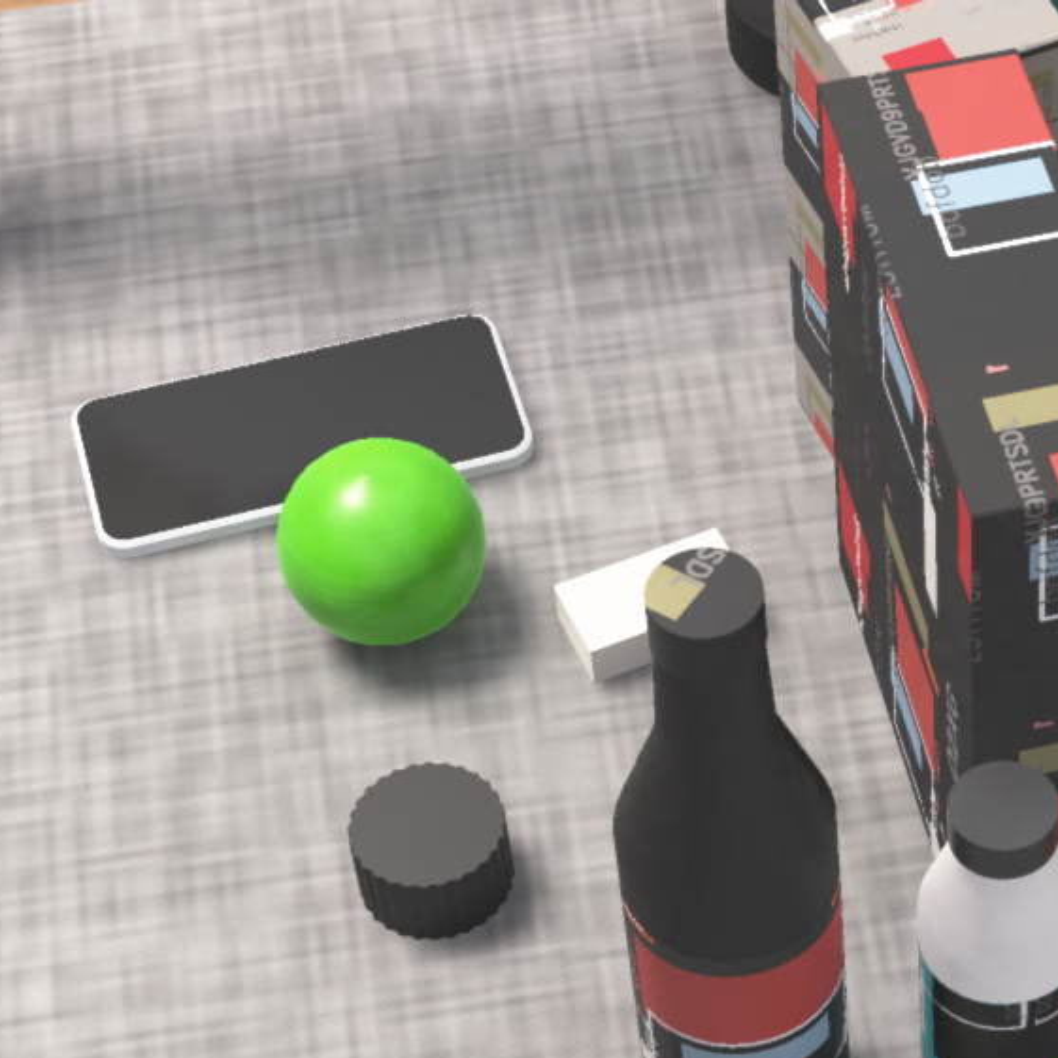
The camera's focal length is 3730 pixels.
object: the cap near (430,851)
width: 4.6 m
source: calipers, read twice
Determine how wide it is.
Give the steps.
4.6 m can't be right, so I'll go by the picture.
Distance from the camera ≈ 112.9 cm
Opposite edges: (354, 864), (507, 838)
Span in pixels = sqrt((507 - 354)^2 + (864 - 838)^2) = 155 px
Real span = distance from the camera * span in pixels / focal length = 112.9 * 155 / 3730 = 4.7 cm
